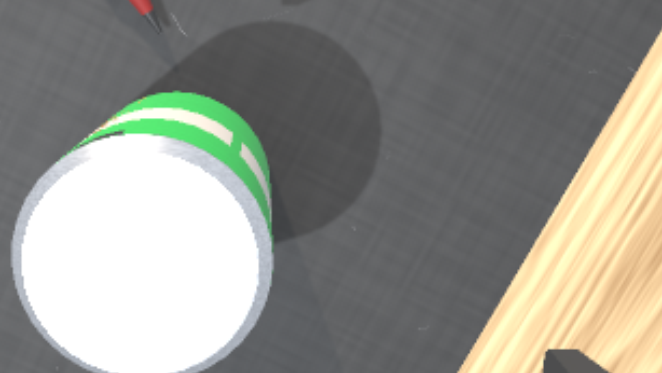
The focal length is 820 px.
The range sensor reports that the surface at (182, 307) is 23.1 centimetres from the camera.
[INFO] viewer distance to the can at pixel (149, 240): 22.6 centimetres
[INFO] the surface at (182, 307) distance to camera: 23.1 centimetres
